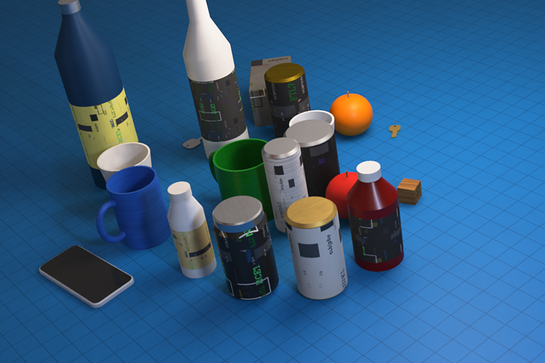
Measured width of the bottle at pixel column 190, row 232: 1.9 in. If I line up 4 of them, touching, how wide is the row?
That would be 7.6 in.
